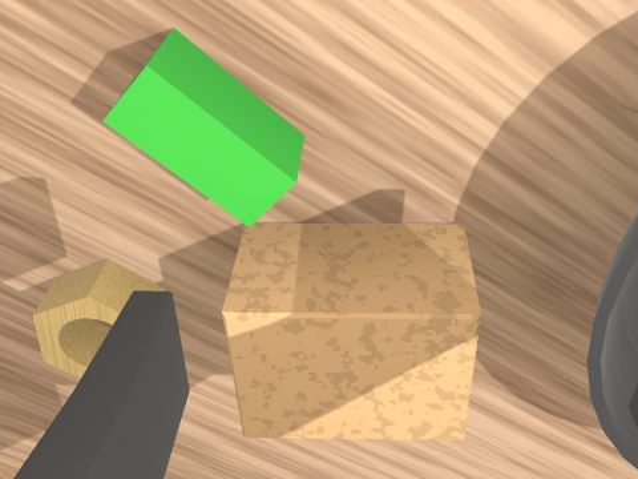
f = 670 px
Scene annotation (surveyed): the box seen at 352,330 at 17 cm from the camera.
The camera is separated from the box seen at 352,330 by 17 cm.
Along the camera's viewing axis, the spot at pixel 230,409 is 26 cm out.
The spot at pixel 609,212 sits 19 cm from the camera.
